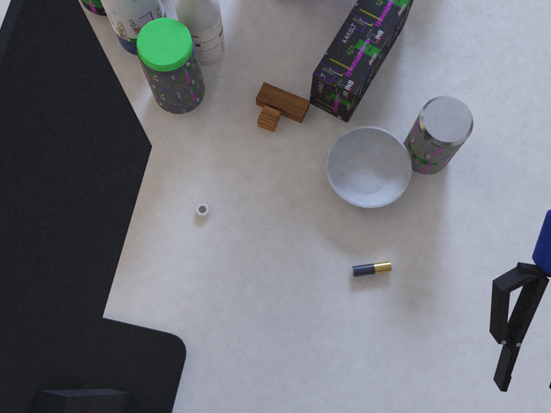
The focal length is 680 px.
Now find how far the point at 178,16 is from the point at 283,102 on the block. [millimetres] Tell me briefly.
Roughly 181 mm in a straight line.
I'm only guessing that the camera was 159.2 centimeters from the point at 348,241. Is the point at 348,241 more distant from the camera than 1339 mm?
No
